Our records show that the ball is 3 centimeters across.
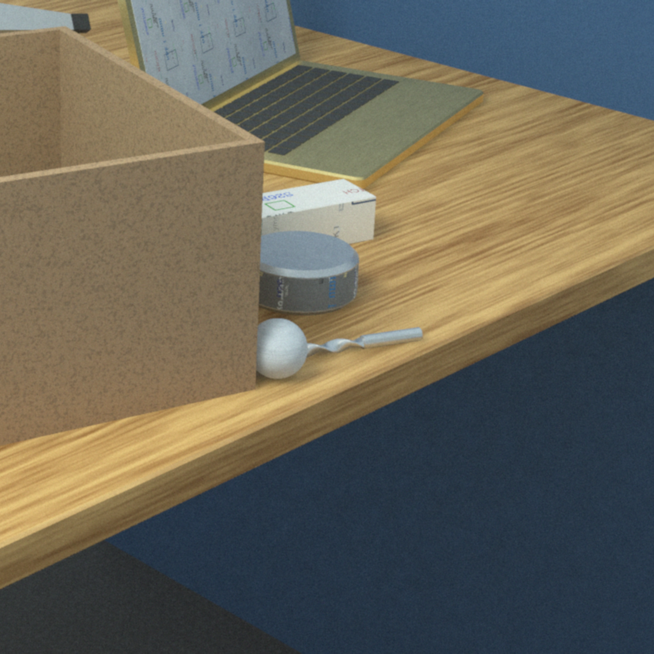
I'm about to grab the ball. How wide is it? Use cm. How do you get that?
Real size = 3.0 cm (as stated)
Answer: 3.0 cm
